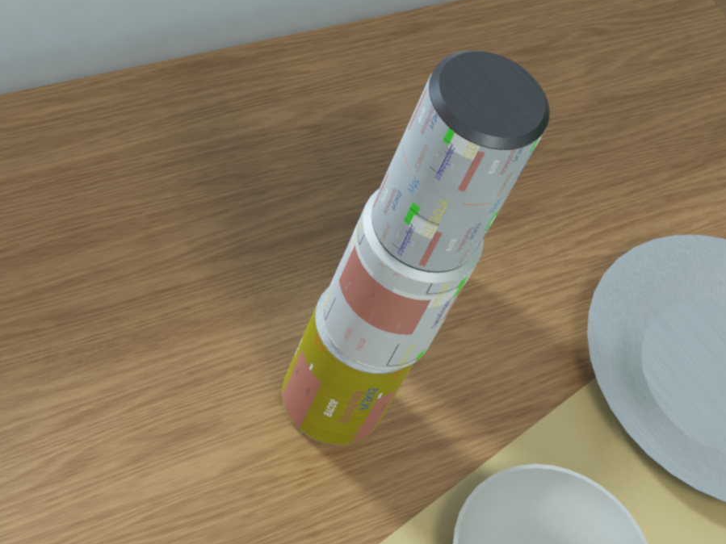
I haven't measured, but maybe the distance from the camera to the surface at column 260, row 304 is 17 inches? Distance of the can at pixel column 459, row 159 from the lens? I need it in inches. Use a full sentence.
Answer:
The range from the camera to the can at pixel column 459, row 159 is 28.9 inches.
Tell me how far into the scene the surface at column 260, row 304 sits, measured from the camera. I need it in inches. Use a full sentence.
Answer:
The z-distance from the camera to the surface at column 260, row 304 is 41.1 inches.
